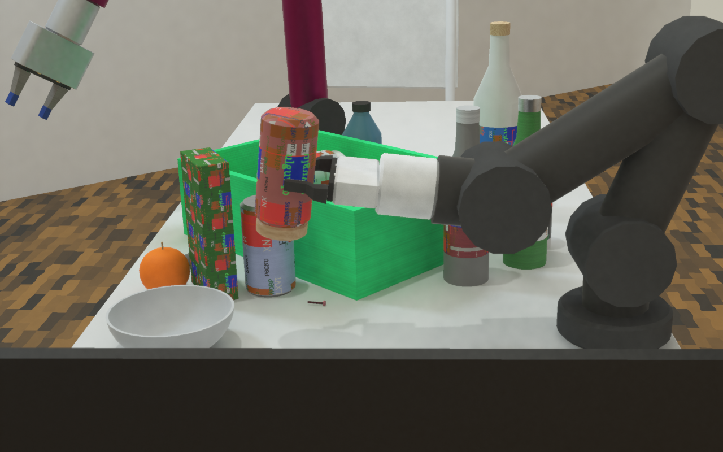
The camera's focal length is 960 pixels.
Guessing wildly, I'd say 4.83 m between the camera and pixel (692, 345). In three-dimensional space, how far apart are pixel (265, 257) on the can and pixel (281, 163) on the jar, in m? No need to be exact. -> about 0.23 m
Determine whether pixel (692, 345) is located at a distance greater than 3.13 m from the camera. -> no
